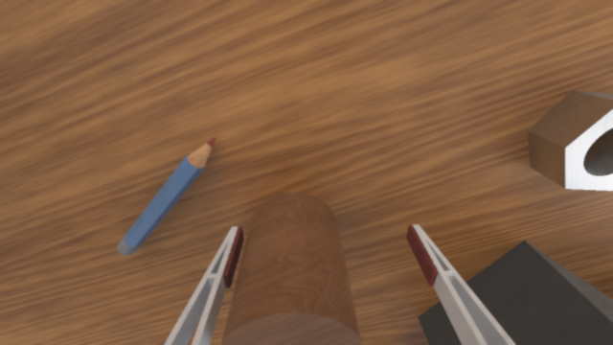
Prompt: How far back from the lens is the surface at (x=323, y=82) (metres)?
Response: Estimated at 0.111 m.

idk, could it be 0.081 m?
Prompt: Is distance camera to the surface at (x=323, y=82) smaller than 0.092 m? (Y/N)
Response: N

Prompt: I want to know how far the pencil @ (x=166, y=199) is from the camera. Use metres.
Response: The camera is 0.126 m from the pencil @ (x=166, y=199).

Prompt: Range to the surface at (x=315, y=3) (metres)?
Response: Roughly 0.097 m from the viewpoint.

